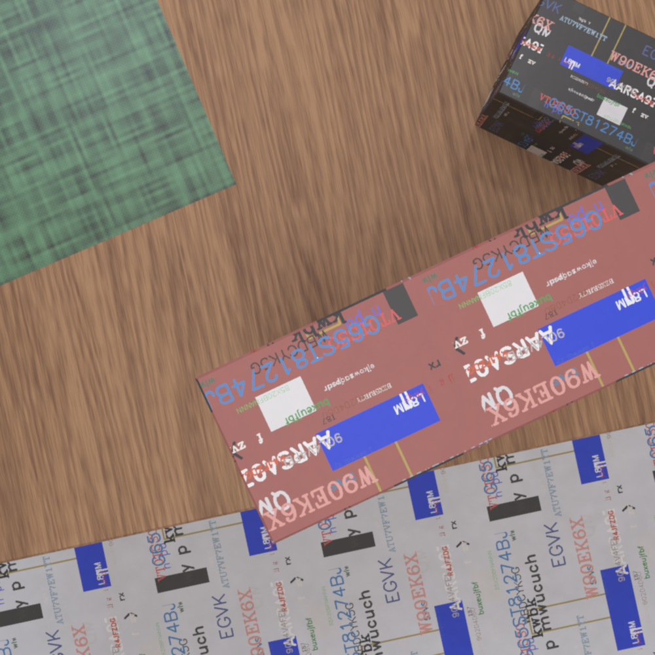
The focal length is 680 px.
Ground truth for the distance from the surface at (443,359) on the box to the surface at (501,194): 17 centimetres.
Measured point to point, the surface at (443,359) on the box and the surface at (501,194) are 17 centimetres apart.
